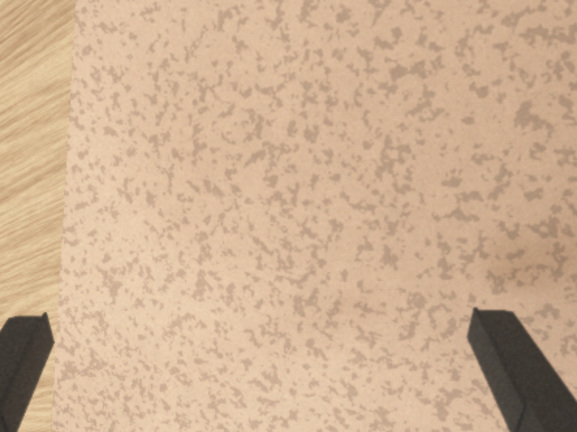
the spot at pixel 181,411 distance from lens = 0.166 m
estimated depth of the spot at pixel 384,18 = 0.119 m
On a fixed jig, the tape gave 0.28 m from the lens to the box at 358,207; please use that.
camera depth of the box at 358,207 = 0.28 m
